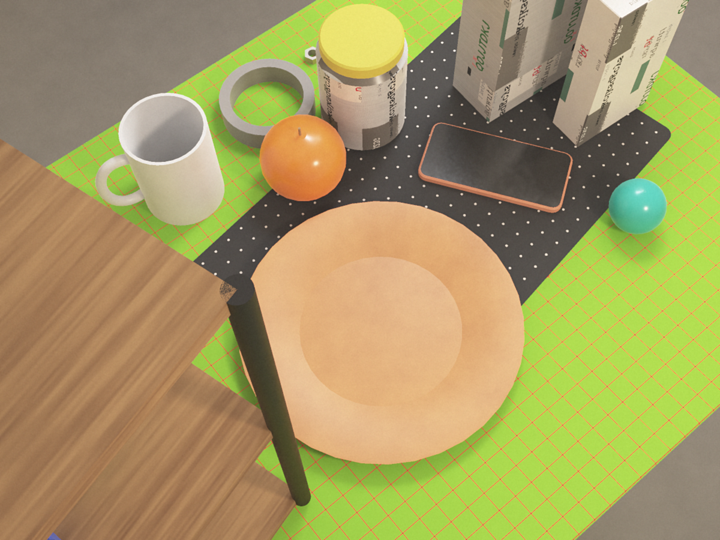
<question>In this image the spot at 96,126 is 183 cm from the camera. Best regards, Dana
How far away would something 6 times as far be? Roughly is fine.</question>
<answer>That would be 1098 cm.</answer>
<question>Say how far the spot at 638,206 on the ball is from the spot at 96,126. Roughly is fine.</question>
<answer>It comes to 129 cm.</answer>
